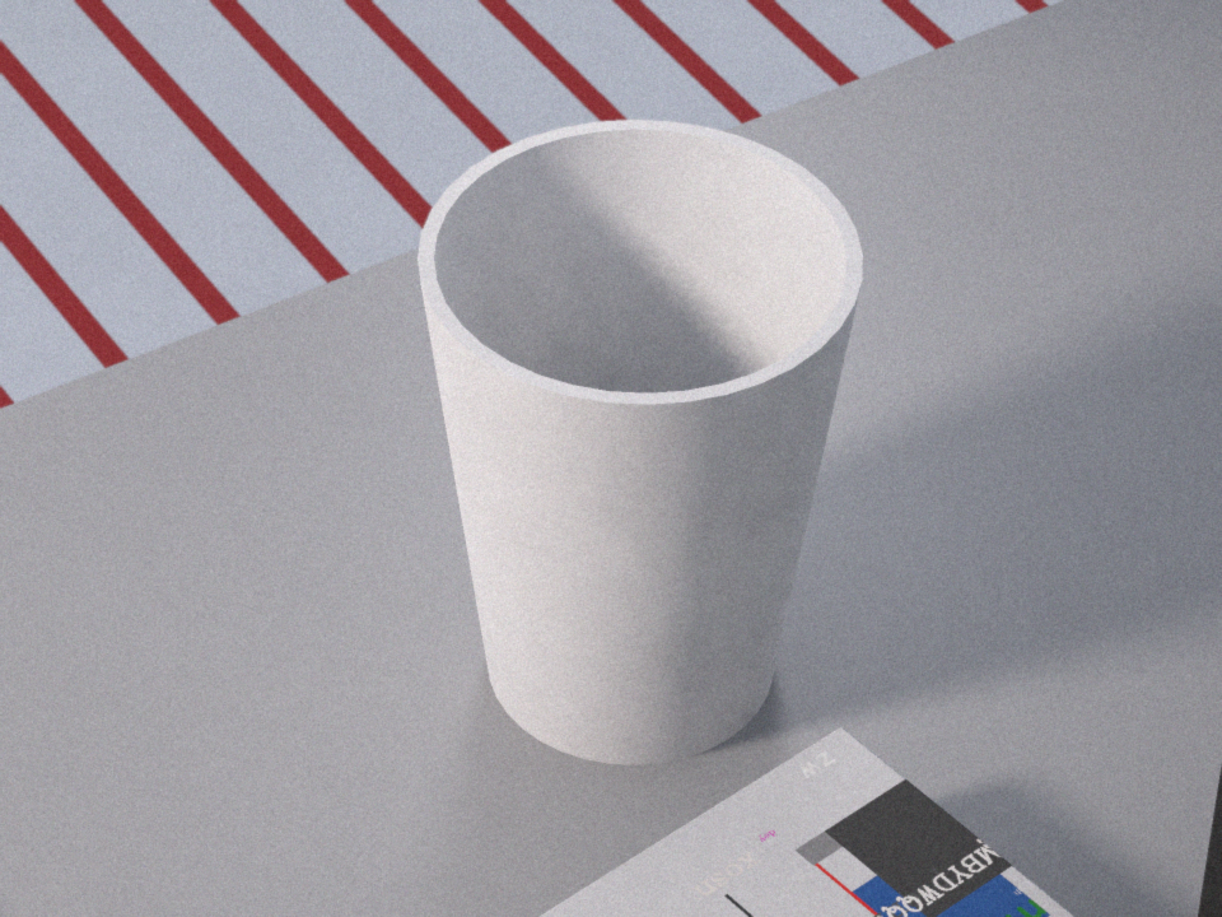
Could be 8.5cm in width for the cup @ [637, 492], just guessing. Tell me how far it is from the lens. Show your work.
True span ≈ 7.2 cm
Opposite edges: (453, 472), (833, 406)
Span in the image = √((833 − 453)² + (472 − 406)²) = 386 px
Focal length ≈ 4310 px
Depth = focal length × true span / span in the image = 4310 × 7.2 / 386 = 80.4 cm
